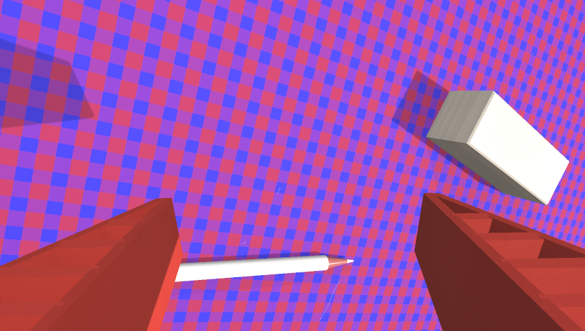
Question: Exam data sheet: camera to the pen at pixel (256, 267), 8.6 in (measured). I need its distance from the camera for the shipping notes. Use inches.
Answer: 8.6 in.

